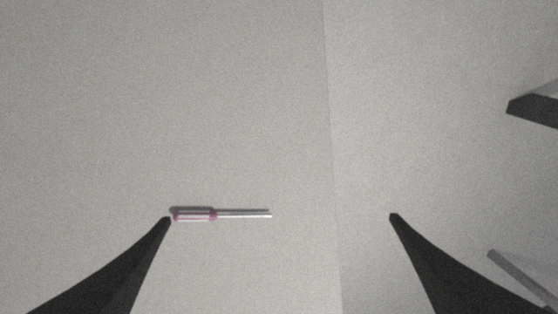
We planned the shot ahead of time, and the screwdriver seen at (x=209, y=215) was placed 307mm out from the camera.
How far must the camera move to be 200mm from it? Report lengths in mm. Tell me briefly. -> That comes to 107mm.
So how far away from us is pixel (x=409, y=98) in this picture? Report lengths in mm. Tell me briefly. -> Measured from the camera, pixel (x=409, y=98) is 1203mm away.
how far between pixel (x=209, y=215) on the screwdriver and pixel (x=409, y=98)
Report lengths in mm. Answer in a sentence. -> The direct distance between pixel (x=209, y=215) on the screwdriver and pixel (x=409, y=98) works out to 1175mm.
